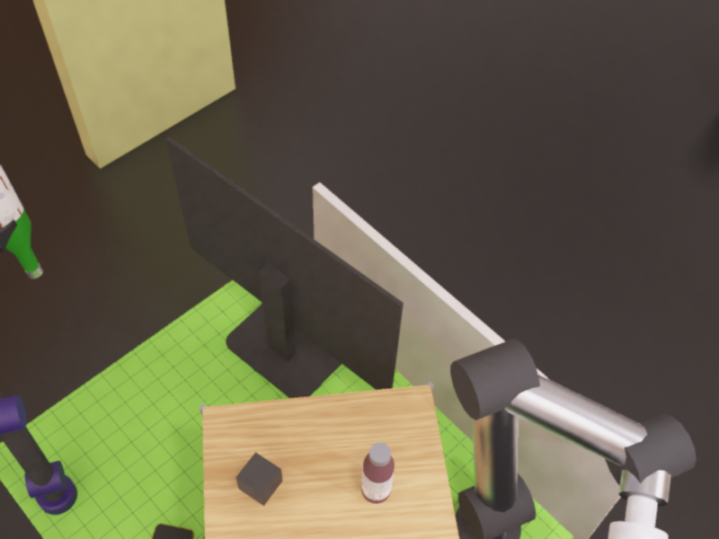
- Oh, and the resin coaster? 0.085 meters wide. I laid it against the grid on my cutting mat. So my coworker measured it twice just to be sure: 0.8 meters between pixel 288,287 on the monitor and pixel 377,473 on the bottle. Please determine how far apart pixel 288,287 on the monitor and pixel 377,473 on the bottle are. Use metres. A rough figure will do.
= 0.8
